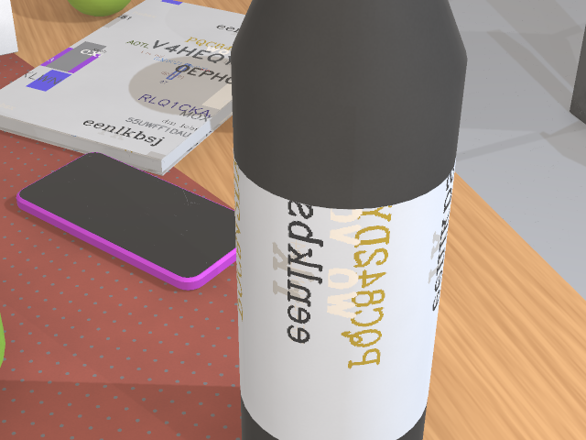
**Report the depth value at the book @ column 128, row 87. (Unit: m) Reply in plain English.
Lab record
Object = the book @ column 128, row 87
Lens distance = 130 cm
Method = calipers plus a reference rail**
That's 1.3 m.

